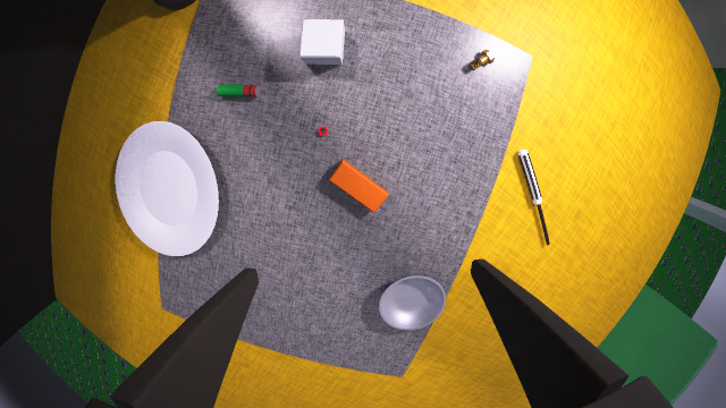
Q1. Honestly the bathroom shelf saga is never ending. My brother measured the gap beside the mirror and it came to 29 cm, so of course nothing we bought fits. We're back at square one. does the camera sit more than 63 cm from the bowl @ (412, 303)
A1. no

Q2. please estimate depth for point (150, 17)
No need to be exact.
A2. Estimated at 27 cm.

